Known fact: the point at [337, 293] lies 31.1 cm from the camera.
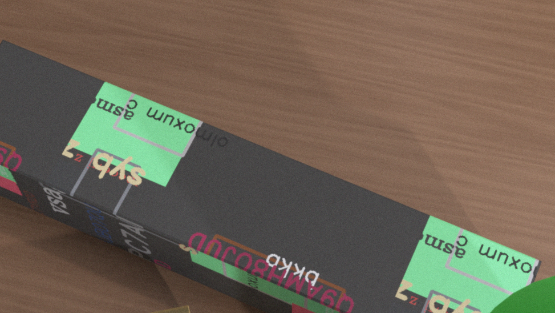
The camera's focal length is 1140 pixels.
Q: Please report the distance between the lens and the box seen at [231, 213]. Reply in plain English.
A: The camera is 32.1 cm from the box seen at [231, 213].
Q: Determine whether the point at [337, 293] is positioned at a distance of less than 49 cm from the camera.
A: yes
